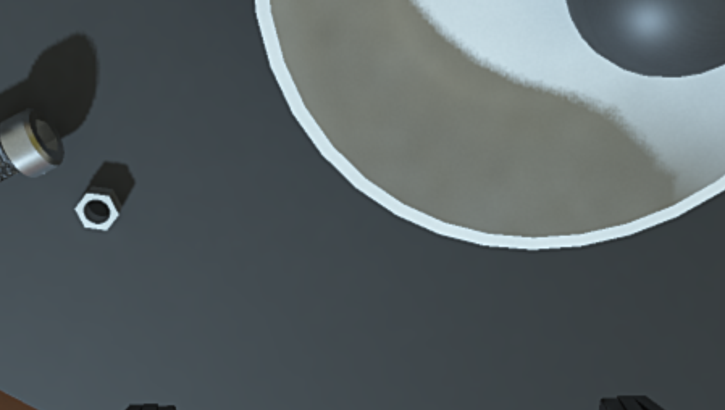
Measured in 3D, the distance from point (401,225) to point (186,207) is 6 cm.
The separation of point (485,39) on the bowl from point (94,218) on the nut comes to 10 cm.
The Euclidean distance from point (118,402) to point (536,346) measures 11 cm.
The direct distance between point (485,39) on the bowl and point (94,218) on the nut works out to 10 cm.
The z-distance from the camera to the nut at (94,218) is 18 cm.
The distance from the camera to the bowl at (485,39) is 17 cm.
